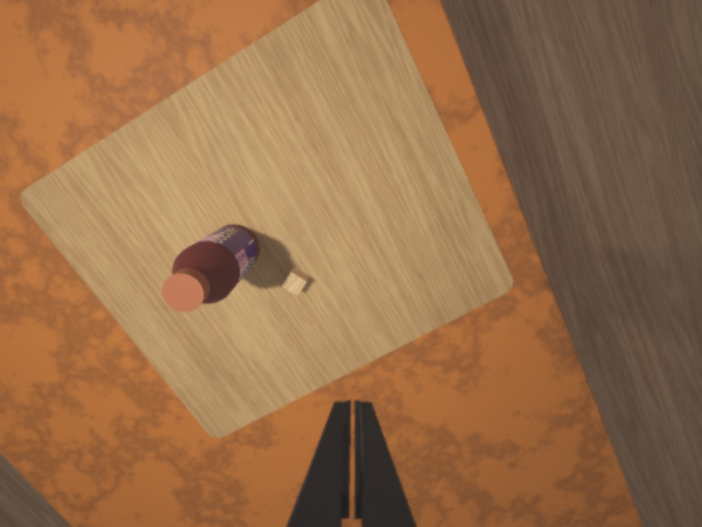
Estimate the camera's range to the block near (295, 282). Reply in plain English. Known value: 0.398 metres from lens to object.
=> I'll go with the given 0.398 metres.
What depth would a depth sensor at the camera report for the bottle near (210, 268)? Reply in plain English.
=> It's 0.289 metres away.
